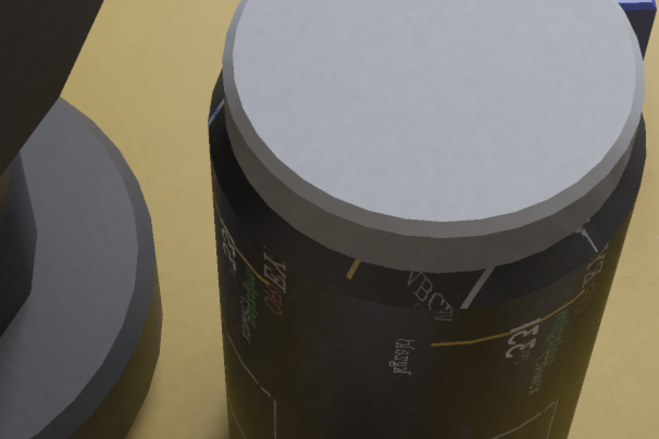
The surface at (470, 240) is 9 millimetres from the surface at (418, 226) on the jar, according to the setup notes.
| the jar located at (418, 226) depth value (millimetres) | 270 |
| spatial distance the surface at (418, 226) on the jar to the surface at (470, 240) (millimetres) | 9 |
